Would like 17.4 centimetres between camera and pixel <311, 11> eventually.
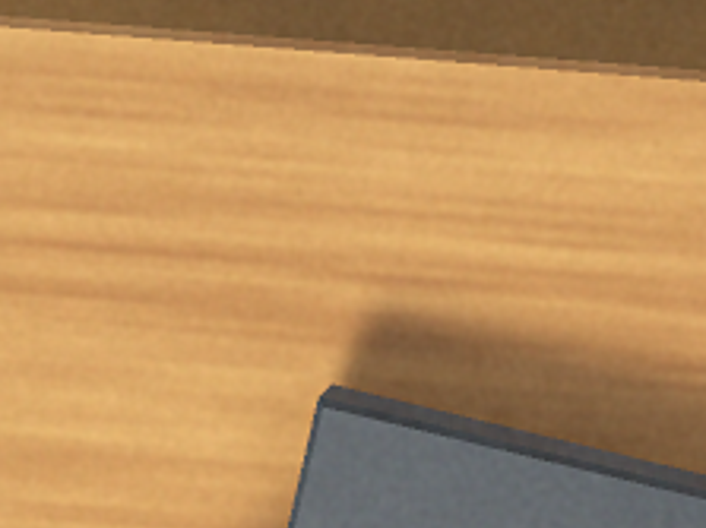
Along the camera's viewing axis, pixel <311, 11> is 113.9 centimetres out.
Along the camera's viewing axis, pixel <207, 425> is 28.9 centimetres out.
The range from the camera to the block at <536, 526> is 26.5 centimetres.
